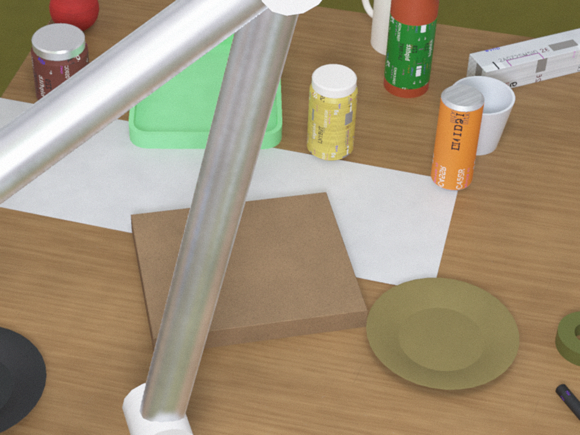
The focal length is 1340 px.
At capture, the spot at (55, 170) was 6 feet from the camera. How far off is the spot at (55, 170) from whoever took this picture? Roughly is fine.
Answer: The depth is 6 feet.
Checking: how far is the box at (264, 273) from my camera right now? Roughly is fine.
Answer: It's 5 feet away.
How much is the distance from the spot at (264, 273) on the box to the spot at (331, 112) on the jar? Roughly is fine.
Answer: Straight line: 1 foot.
